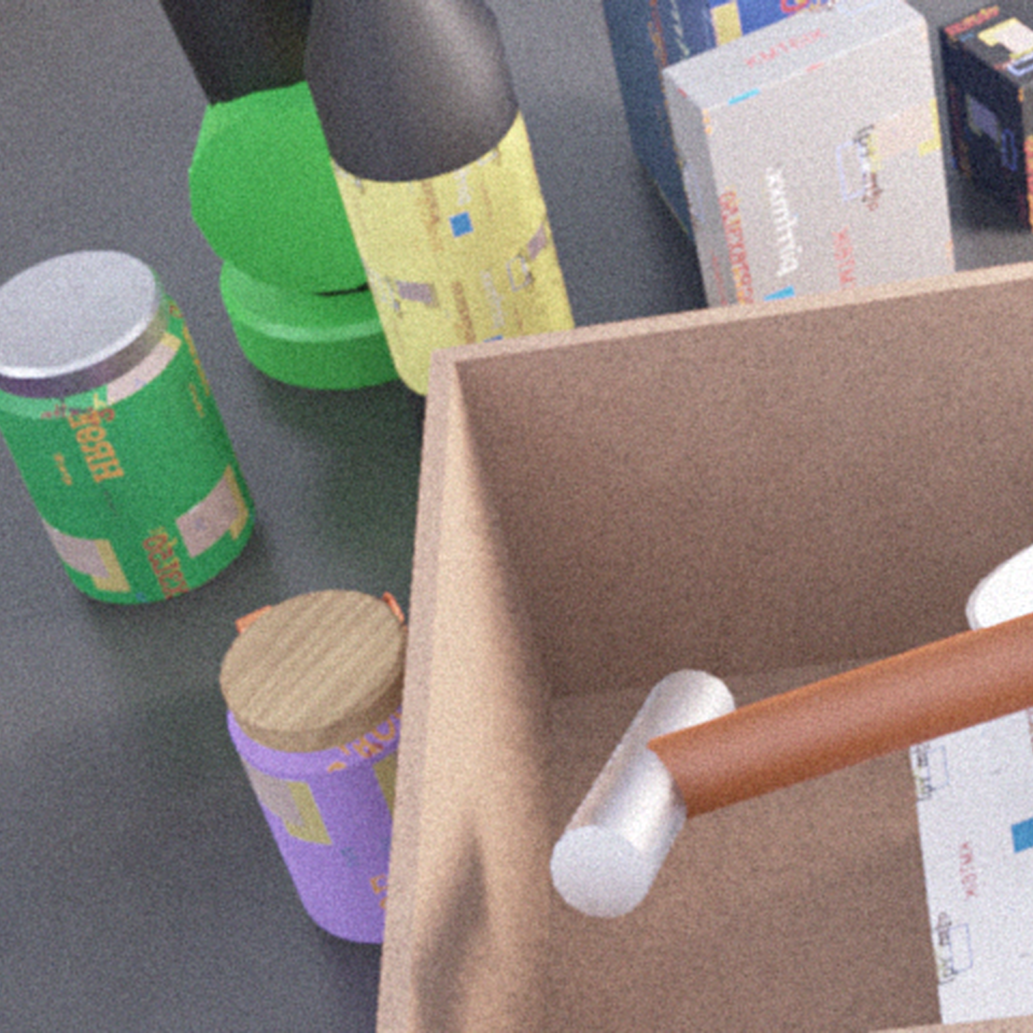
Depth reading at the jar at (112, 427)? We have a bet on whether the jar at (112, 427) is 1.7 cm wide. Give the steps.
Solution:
True span ≈ 8.0 cm
Opposite edges: (18, 469), (208, 387)
Span in pixels = sqrt((208 - 18)^2 + (469 - 387)^2) = 207 px
Focal length ≈ 2530 px
Depth = focal length * true span / span in pixels = 2530 * 8.0 / 207 = 97.8 cm
